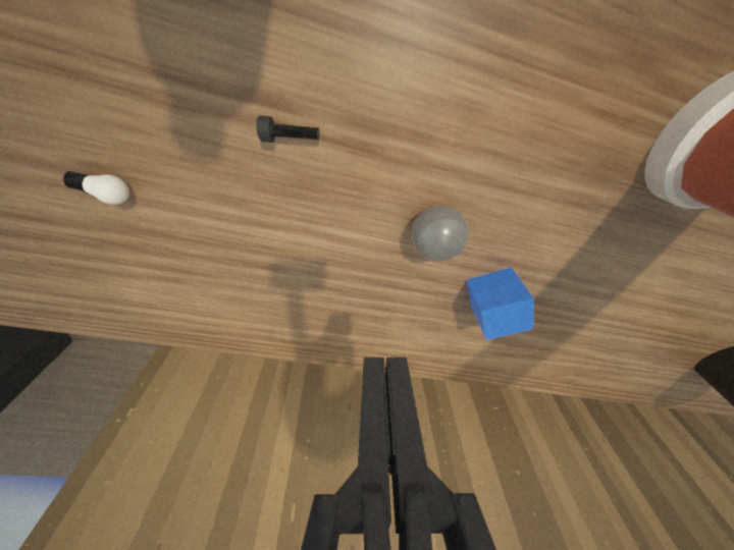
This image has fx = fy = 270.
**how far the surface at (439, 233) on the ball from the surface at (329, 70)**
~12.2 cm

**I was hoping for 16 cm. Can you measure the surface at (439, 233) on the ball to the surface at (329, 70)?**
~12.2 cm

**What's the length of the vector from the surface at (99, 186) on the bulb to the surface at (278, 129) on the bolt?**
~13.1 cm

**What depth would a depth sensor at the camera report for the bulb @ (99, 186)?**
~18.7 cm

